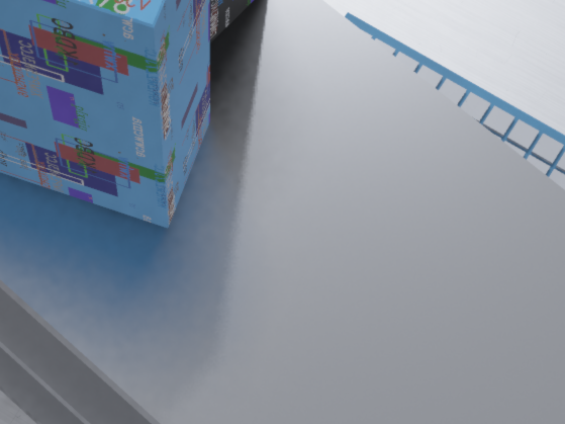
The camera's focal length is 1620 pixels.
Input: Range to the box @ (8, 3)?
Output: 593 mm
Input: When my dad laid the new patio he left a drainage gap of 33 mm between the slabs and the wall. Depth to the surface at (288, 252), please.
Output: 751 mm
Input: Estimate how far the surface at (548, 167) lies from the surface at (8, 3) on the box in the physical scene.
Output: 582 mm
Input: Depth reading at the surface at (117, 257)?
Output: 746 mm
